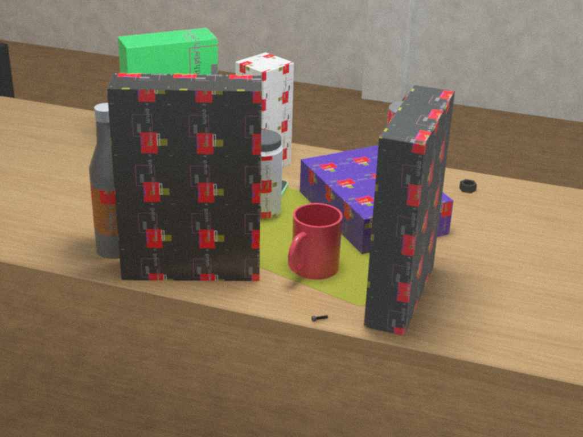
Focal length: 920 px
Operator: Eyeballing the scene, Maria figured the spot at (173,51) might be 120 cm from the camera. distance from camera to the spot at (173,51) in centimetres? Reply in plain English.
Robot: The scene depth at the spot at (173,51) is 160 cm.
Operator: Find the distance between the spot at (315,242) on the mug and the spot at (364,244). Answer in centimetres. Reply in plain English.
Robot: The spot at (315,242) on the mug and the spot at (364,244) are 11 cm apart.
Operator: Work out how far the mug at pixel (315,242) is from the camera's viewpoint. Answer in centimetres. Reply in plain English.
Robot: The range from the camera to the mug at pixel (315,242) is 131 cm.
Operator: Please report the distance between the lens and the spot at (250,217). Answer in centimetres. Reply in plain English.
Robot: The range from the camera to the spot at (250,217) is 128 cm.
